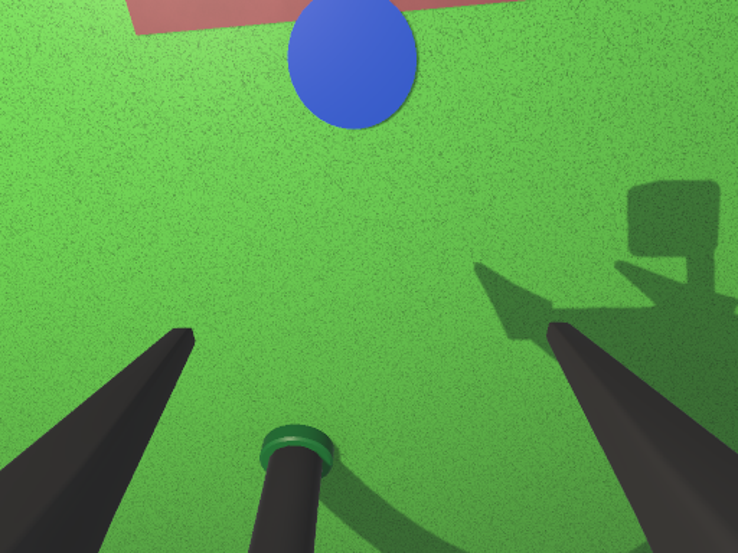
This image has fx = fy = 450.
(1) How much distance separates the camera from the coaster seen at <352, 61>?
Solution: About 32.8 cm
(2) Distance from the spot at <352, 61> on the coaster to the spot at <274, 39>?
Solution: About 5.9 cm
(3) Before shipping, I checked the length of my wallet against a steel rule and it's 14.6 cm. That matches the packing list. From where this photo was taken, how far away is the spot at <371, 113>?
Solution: About 34.7 cm
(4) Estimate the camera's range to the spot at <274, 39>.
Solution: About 32.6 cm
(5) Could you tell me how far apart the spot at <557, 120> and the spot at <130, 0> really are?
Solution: About 32.7 cm
